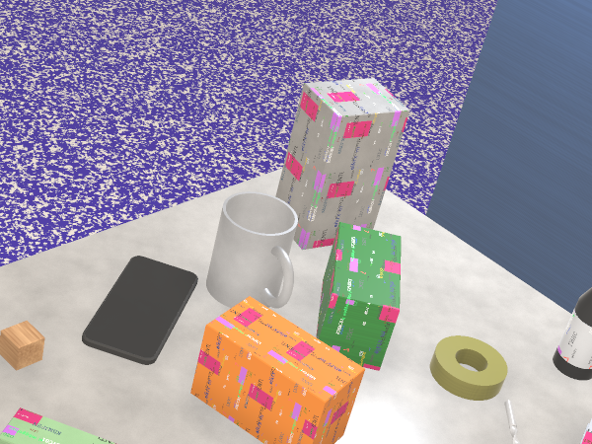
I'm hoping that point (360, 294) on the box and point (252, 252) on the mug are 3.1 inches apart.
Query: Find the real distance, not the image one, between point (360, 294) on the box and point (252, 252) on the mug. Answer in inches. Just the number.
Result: 4.3
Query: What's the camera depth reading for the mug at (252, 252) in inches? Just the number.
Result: 43.2
